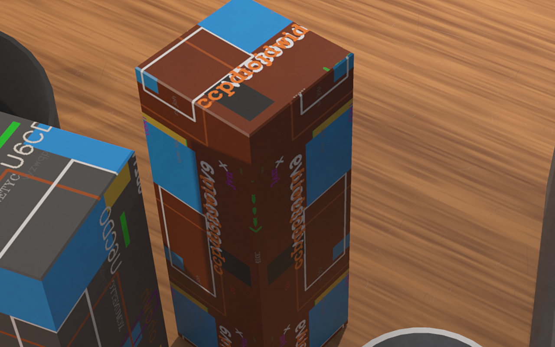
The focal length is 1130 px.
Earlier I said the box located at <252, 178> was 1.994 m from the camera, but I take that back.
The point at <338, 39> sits 0.809 m from the camera.
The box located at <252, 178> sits 0.477 m from the camera.
